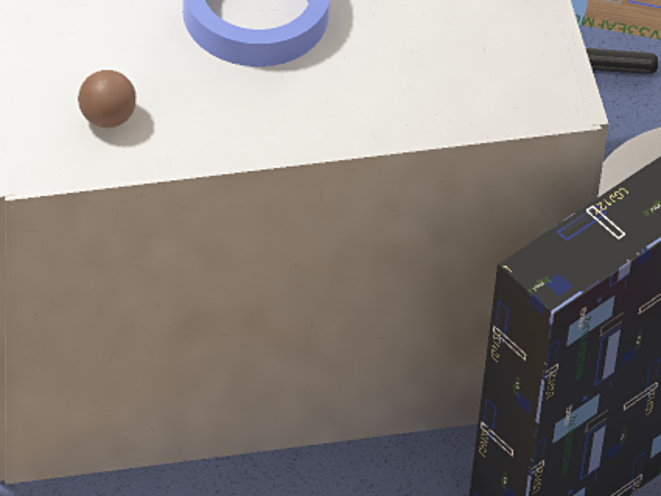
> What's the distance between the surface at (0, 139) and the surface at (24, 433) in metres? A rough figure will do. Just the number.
0.3
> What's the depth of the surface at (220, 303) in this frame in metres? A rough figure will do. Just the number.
3.4
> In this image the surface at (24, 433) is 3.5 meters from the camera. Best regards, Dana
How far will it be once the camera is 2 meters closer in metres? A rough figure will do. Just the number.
1.5
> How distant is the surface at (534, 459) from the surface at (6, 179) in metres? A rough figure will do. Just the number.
0.4
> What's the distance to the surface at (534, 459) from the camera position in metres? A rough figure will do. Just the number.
3.4
